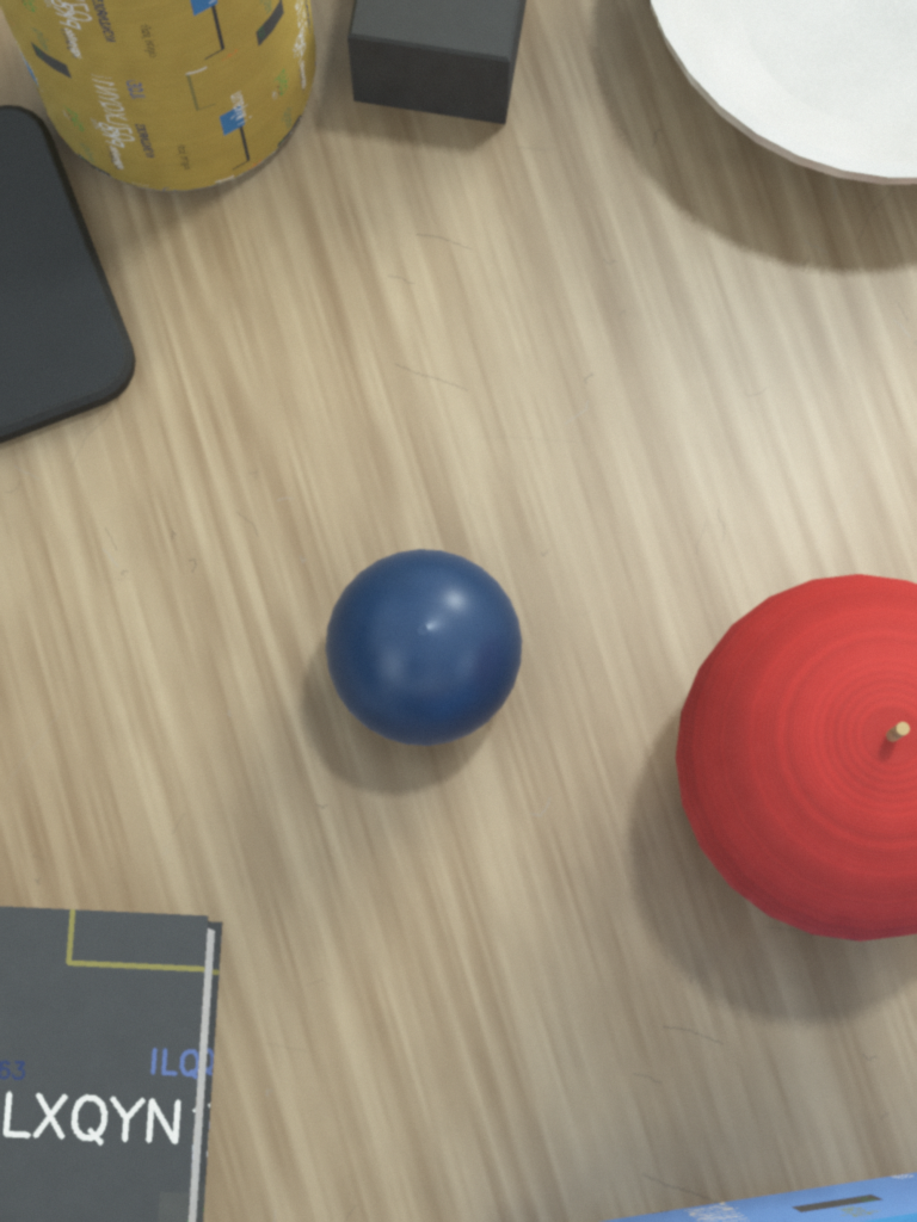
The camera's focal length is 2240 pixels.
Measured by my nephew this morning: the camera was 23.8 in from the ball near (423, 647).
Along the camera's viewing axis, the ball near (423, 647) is 23.8 in out.
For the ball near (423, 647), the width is 2.1 in.
